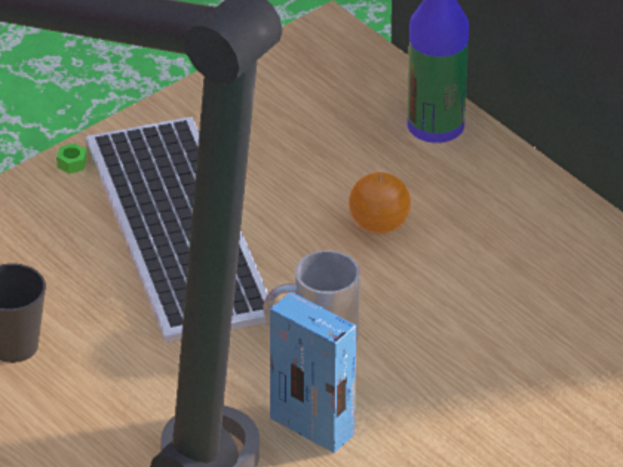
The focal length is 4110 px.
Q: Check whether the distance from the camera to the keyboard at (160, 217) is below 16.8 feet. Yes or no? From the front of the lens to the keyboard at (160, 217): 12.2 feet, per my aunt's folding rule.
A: Yes.
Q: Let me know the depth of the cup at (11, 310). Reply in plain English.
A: The range from the camera to the cup at (11, 310) is 11.6 feet.
